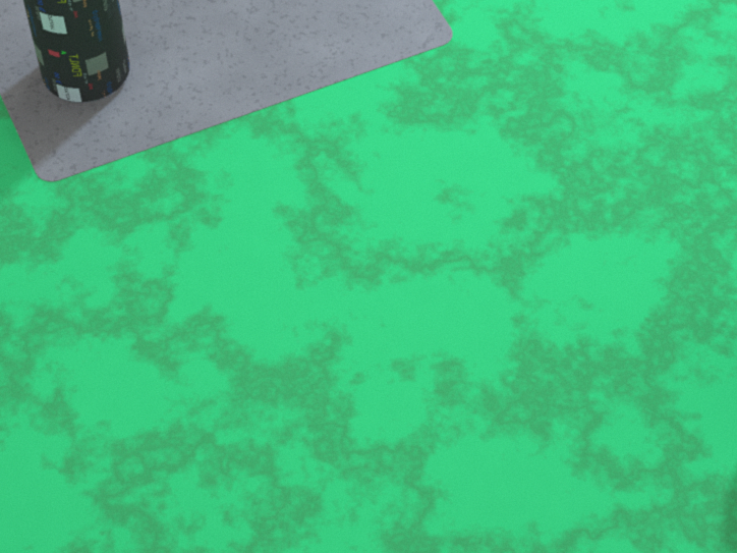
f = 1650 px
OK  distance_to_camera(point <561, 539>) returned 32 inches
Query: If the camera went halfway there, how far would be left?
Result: 16 inches.
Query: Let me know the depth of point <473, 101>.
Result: 38 inches.
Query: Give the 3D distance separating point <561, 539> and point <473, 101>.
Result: 11 inches.
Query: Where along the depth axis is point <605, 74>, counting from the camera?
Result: 39 inches.
